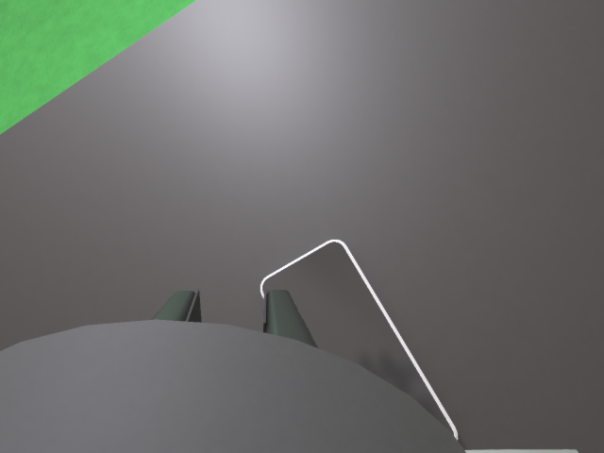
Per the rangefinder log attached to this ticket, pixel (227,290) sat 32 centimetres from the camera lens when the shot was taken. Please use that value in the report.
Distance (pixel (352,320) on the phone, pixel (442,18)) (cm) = 25.5
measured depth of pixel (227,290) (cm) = 32
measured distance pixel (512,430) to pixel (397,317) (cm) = 8.7
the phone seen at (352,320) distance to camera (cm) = 28.2
